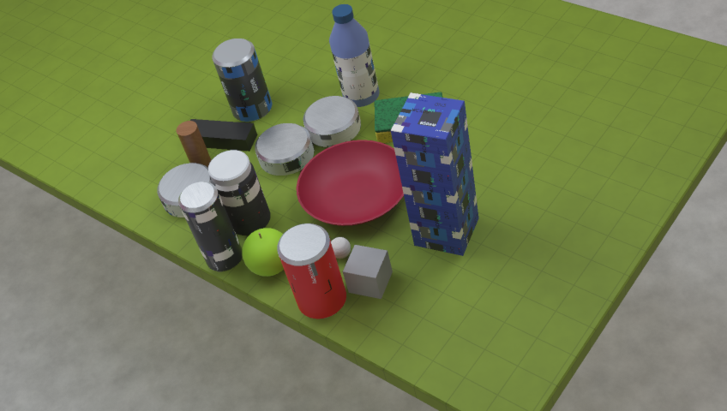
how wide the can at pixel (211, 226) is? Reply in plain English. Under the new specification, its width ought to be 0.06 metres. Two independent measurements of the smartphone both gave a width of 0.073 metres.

Approximately 0.05 metres.

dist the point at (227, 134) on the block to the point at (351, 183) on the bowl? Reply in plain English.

Around 0.22 metres, point to point.

